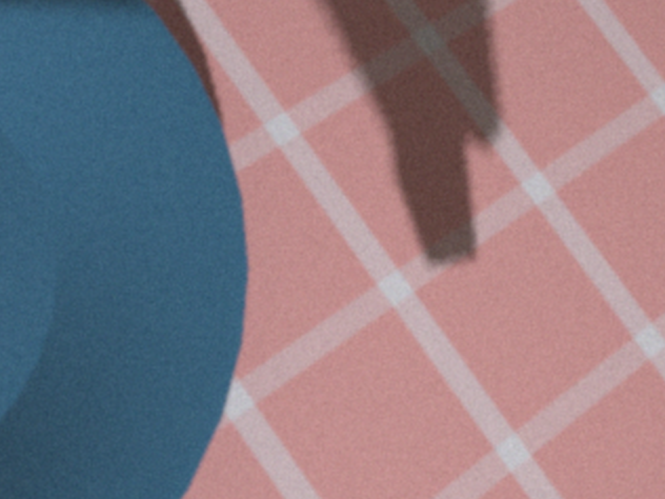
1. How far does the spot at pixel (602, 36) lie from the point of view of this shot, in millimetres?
221 mm.
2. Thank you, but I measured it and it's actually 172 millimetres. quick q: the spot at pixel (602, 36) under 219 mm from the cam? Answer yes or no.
Yes.
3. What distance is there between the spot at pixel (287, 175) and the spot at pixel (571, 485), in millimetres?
64 mm.
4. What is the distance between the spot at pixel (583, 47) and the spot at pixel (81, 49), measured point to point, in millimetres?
85 mm.
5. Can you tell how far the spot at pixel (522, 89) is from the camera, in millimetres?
165 mm.
